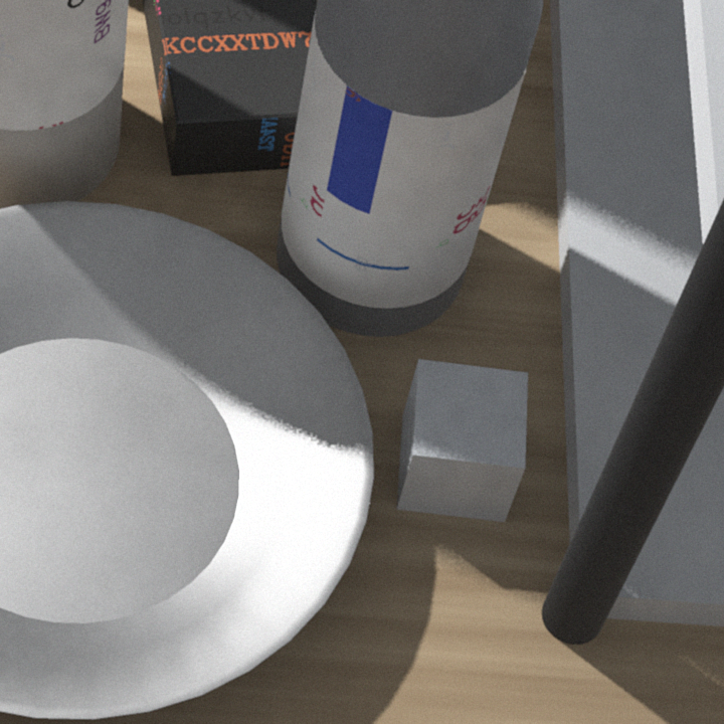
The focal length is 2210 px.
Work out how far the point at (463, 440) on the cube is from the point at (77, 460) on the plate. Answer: Roughly 4.1 inches
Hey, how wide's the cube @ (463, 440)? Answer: Roughly 1.3 inches
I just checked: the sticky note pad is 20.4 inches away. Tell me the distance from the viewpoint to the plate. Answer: Roughly 23.4 inches
